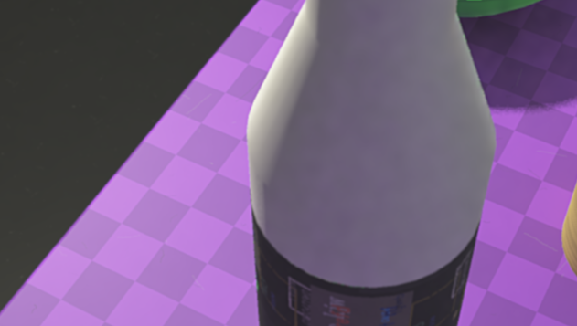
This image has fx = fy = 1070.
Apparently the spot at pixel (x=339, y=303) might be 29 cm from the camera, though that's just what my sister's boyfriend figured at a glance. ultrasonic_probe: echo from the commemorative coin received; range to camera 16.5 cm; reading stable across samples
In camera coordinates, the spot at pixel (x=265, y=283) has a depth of 28.5 cm.
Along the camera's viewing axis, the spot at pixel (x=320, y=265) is 25.4 cm out.
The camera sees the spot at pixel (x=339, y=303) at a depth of 26.4 cm.
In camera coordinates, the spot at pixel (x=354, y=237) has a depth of 24.1 cm.
